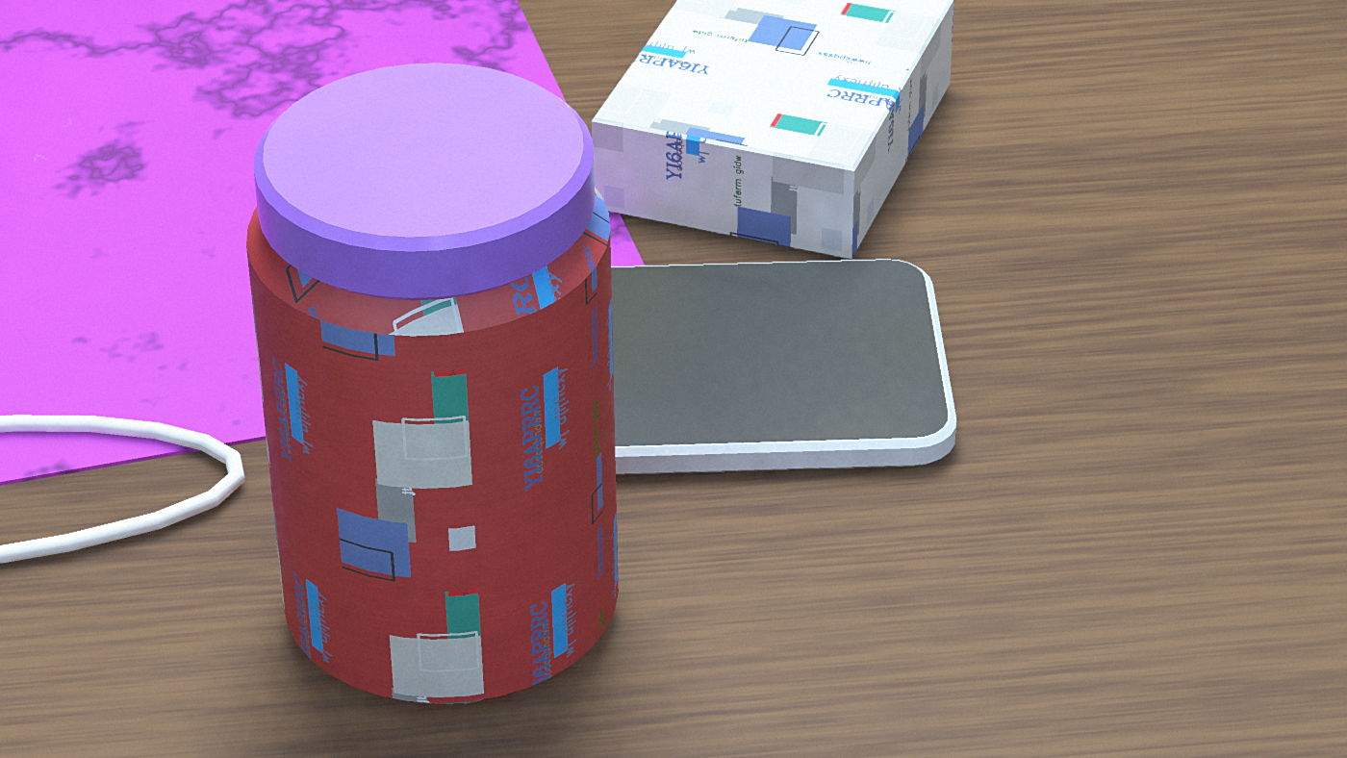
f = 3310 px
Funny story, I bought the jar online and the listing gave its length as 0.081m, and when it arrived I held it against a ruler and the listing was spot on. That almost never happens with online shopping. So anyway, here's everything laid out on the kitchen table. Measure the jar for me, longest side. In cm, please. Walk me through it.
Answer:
Real size = 8.1 cm (your figure)
So the length is 8.1 cm.
